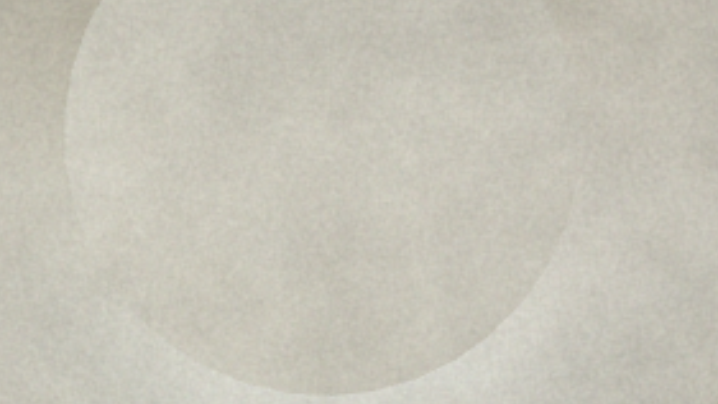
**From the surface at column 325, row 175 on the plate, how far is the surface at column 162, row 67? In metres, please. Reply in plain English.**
They're about 0.032 m apart.

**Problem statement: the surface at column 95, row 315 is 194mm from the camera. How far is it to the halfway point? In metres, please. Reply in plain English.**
That comes to 0.097 m.

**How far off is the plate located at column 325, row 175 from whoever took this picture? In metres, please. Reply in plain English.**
It's 0.192 m away.

